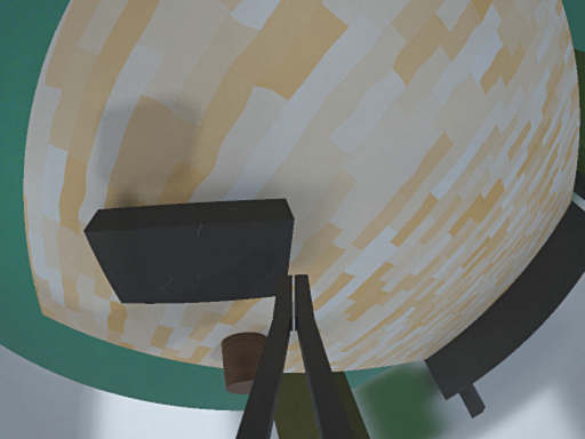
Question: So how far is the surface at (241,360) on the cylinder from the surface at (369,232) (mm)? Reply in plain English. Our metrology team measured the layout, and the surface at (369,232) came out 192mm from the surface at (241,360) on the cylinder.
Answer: Taking depth into account, the surface at (241,360) on the cylinder and the surface at (369,232) are 192mm apart.

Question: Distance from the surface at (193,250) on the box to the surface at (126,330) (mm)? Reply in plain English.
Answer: As the crow flies, the surface at (193,250) on the box to the surface at (126,330) is 194mm.

